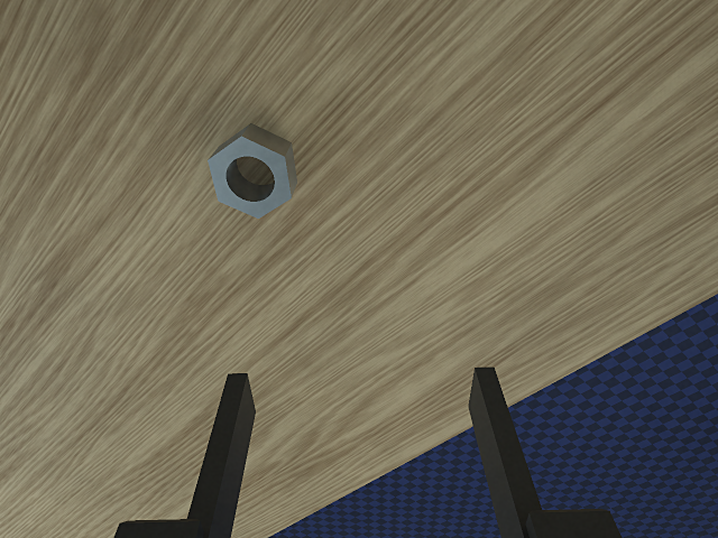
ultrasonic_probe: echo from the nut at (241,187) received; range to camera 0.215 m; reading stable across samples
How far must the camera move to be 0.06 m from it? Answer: 0.155 m
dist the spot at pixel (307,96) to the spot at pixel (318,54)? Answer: around 0.017 m
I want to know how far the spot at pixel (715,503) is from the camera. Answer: around 1.754 m
